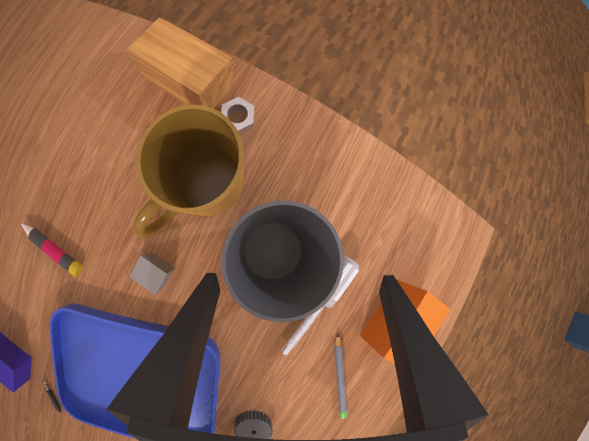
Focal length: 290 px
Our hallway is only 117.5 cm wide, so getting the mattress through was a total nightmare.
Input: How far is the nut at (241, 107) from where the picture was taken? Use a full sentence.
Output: The camera is separated from the nut at (241, 107) by 27.6 cm.
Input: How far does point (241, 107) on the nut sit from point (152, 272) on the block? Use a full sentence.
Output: Measured in 3D, the distance from point (152, 272) on the block to point (241, 107) on the nut is 18 cm.
